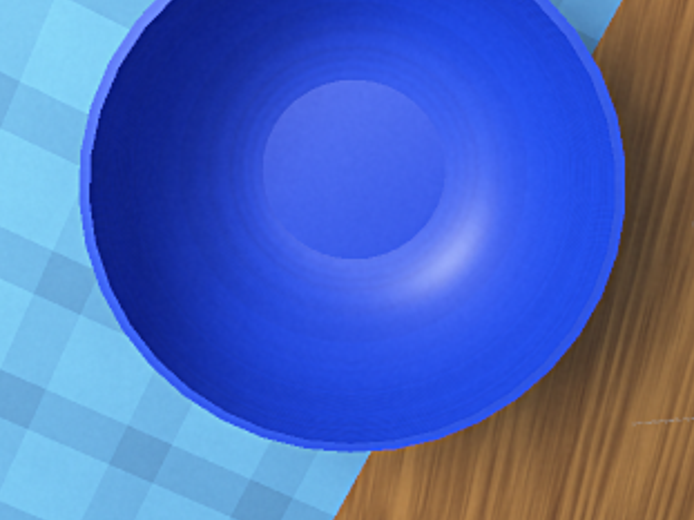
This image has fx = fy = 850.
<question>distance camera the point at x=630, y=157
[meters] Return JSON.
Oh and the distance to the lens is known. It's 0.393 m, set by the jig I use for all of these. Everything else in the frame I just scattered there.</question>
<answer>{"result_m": 0.393}</answer>
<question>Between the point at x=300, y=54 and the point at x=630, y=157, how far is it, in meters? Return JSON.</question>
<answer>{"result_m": 0.161}</answer>
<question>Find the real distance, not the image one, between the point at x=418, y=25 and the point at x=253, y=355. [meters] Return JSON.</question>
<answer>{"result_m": 0.162}</answer>
